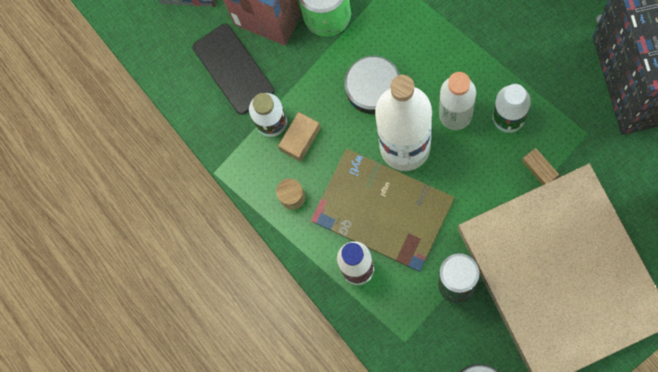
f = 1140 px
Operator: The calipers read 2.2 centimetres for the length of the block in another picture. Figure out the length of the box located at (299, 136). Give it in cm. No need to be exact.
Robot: 6 centimetres
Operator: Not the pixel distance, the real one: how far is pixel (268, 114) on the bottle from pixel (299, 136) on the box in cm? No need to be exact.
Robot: 7 centimetres
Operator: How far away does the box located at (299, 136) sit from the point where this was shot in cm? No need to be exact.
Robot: 170 centimetres
